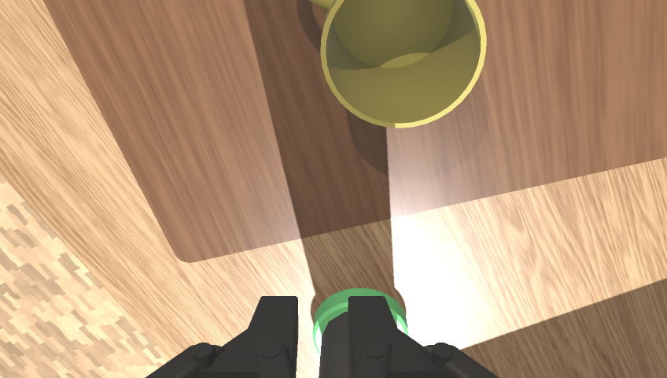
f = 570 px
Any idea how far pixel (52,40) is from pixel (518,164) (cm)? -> 37.1 cm
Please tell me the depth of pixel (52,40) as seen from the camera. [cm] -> 42.4 cm
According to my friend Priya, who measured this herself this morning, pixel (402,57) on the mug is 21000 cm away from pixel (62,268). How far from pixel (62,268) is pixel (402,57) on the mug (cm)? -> About 114.5 cm, going by the photo. Is 21000 cm a typo?
